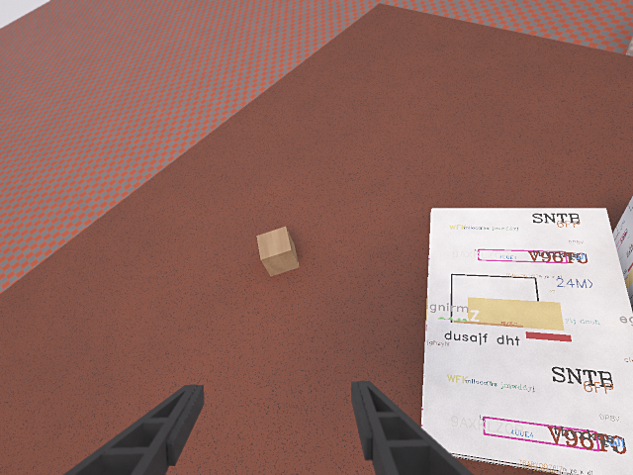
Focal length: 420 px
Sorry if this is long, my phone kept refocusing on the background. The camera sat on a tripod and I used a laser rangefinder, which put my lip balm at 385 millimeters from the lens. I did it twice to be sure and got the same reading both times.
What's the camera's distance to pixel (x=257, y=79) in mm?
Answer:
~2031 millimeters.
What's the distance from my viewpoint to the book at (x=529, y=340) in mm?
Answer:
~309 millimeters.
